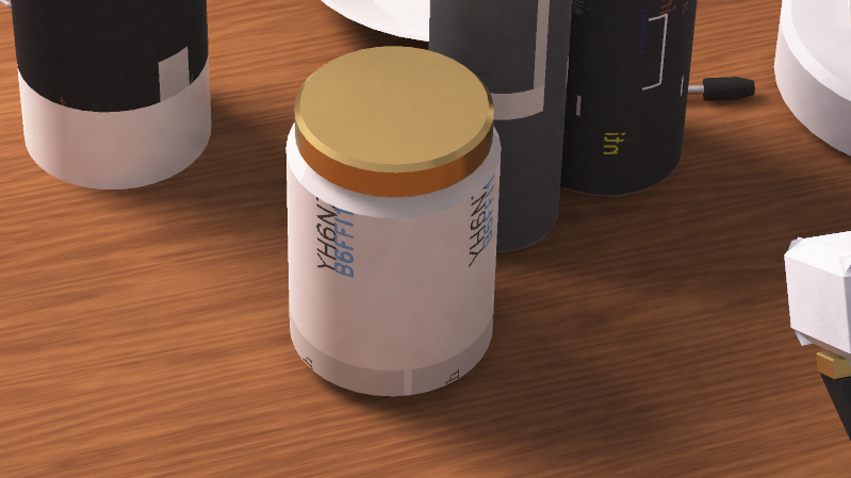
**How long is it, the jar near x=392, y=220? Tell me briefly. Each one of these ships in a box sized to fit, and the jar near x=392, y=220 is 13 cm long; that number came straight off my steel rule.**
It's 13 cm.

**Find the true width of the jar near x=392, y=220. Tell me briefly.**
7.6 cm

